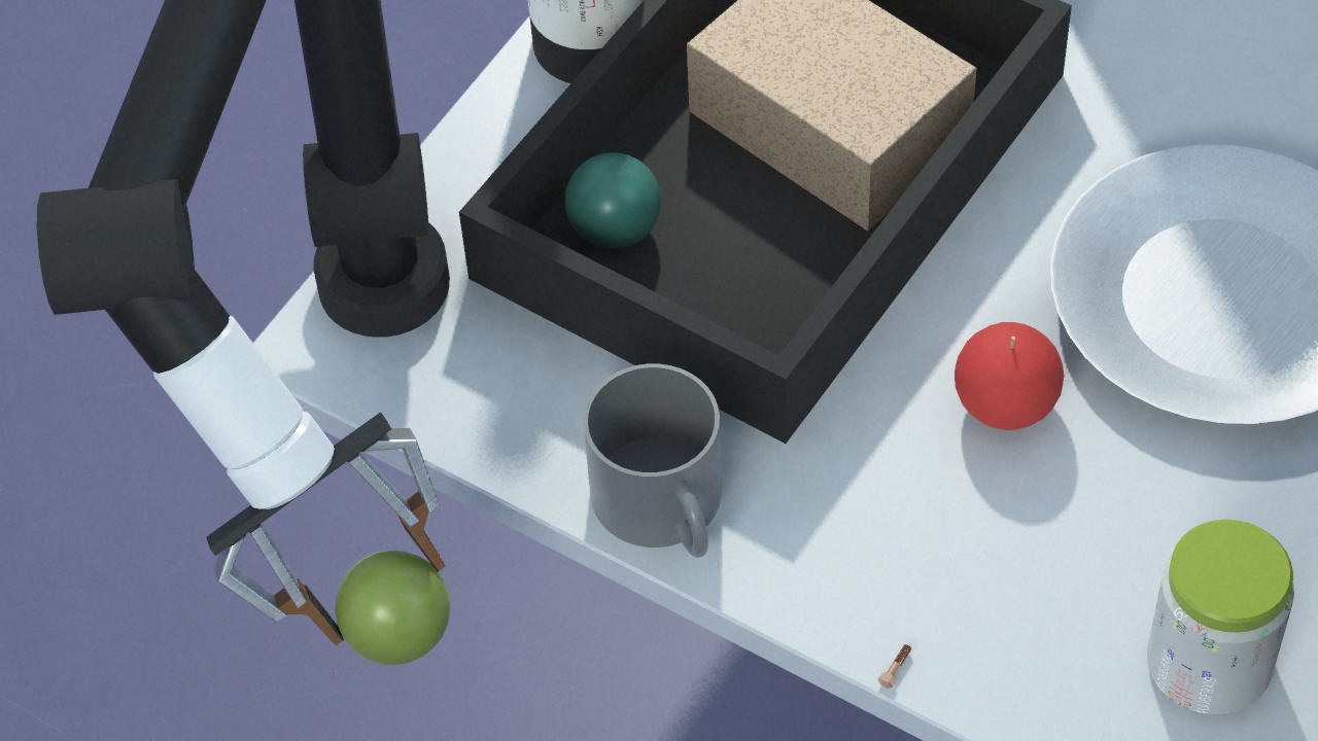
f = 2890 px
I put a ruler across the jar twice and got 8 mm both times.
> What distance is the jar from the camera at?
171 cm.
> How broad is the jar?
I think there's been a mix-up: it looks like 8 cm, not 8 mm.
